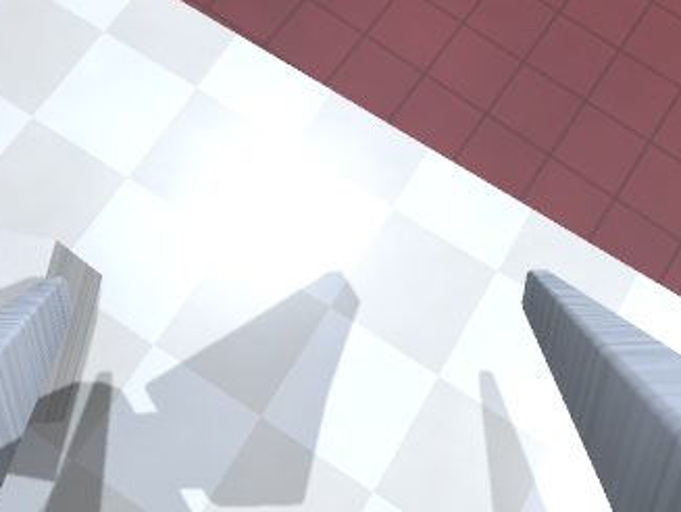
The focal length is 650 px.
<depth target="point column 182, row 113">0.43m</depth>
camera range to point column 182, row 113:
0.43m
